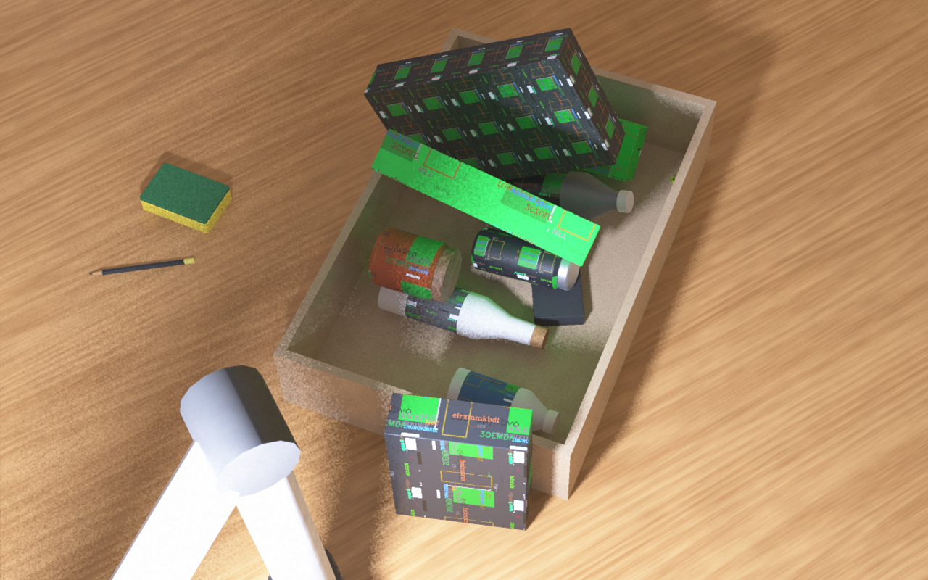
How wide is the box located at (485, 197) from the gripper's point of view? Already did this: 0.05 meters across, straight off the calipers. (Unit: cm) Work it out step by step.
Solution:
Physical span = 5.0 cm (from the question)
Answer: 5.0 cm
